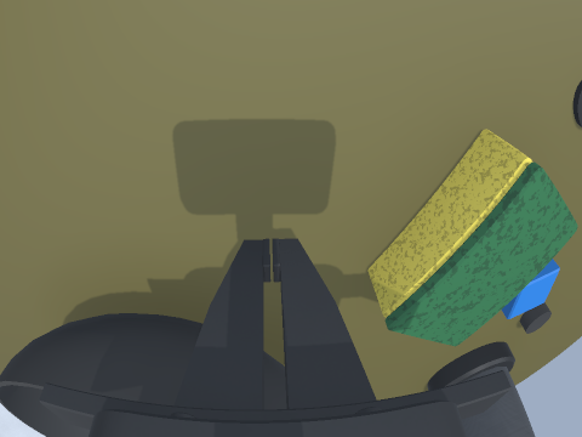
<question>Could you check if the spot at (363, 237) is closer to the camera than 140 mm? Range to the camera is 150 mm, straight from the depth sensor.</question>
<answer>No</answer>
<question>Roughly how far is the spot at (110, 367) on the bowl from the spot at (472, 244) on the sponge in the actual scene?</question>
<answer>142 mm</answer>
